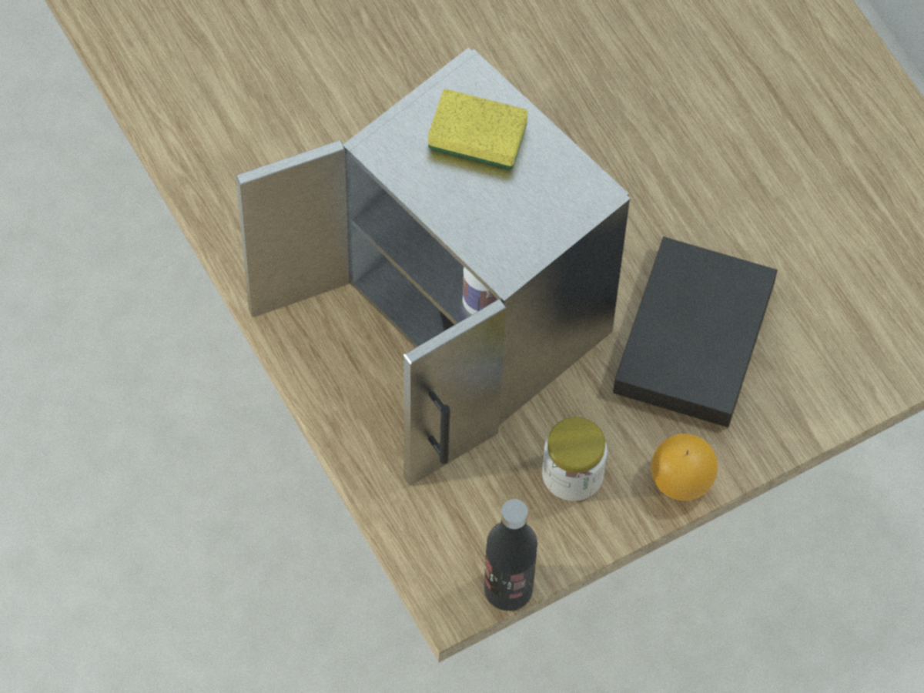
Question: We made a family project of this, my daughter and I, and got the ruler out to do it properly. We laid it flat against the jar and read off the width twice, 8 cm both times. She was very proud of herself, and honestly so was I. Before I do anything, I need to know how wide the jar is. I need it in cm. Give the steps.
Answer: Real size = 8.0 cm (as stated)
So the width is 8.0 cm.
